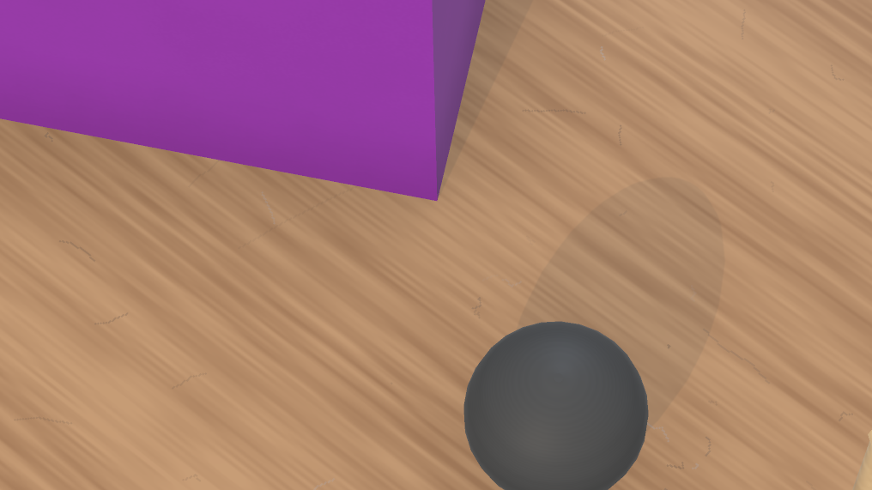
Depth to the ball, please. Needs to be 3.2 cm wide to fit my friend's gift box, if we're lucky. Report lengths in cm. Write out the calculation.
Real size ≈ 3.9 cm
Edges: (491, 478), (620, 348)
Apparent size = √((620 − 491)² + (478 − 348)²) = 183 px
Focal length ≈ 2790 px
Depth = focal length × real size / apparent size = 2790 × 3.9 / 183 = 59.5 cm
